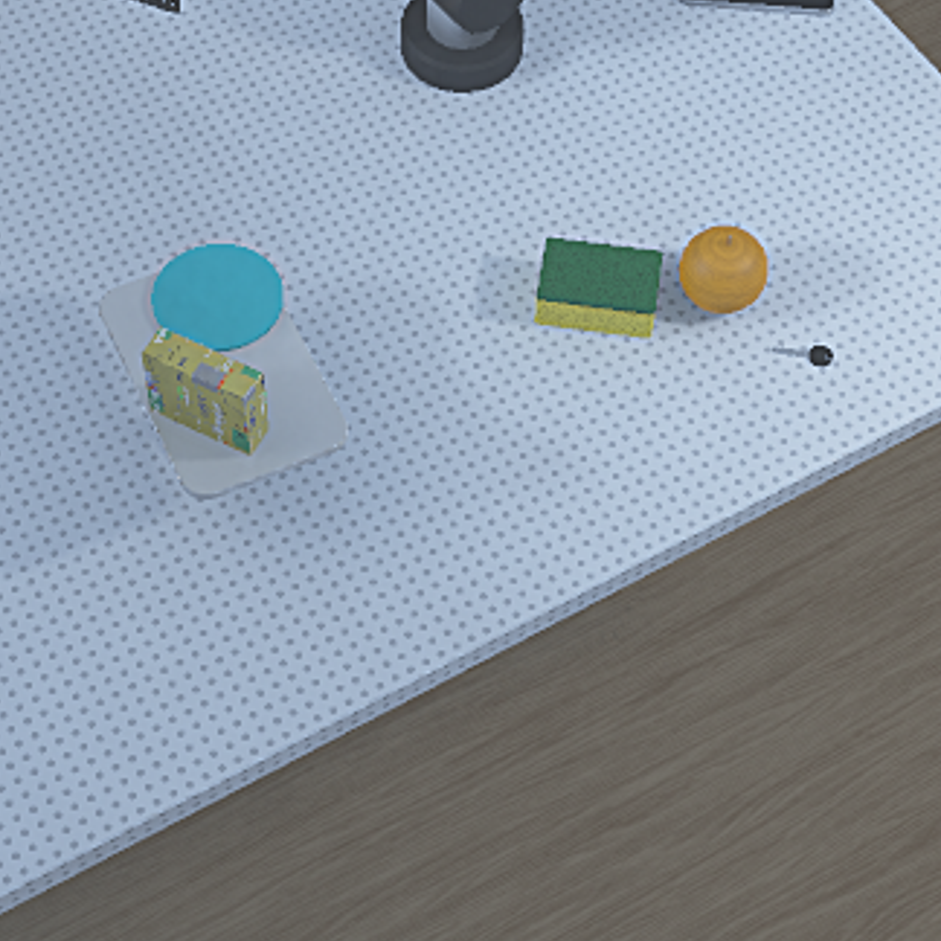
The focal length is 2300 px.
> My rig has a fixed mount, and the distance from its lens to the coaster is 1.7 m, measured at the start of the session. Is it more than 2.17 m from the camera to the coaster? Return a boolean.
False
